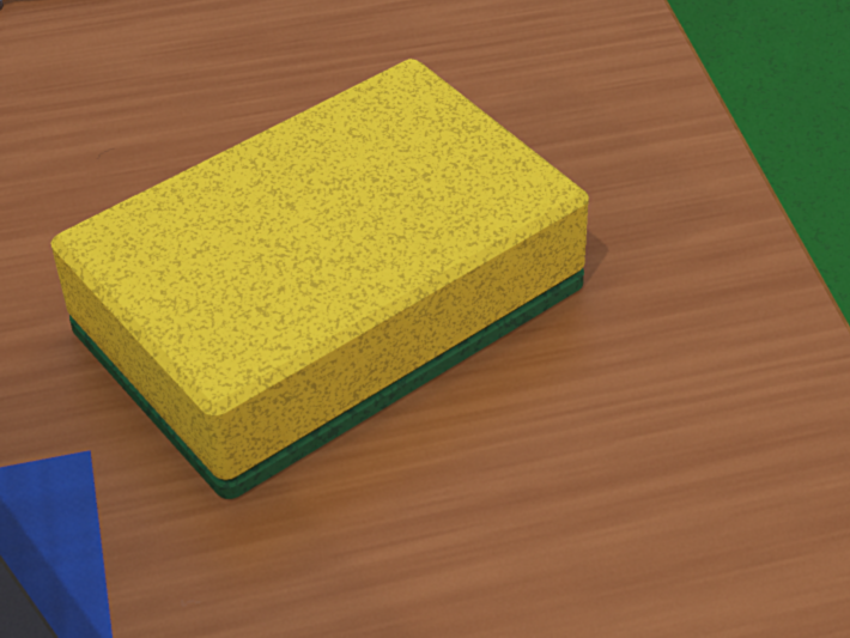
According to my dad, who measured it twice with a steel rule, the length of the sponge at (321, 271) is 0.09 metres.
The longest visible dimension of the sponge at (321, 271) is 0.09 metres.
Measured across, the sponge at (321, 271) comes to 0.06 metres.
